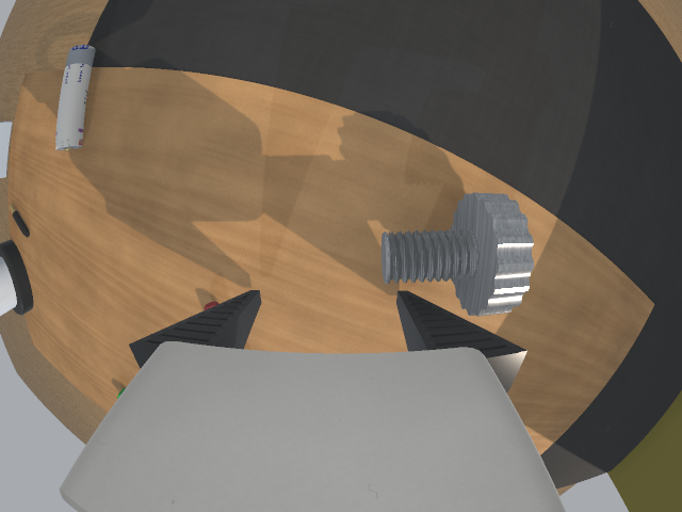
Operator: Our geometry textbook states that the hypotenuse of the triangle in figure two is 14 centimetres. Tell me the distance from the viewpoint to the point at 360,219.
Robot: about 11.9 centimetres
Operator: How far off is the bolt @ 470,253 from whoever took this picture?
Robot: about 9 centimetres
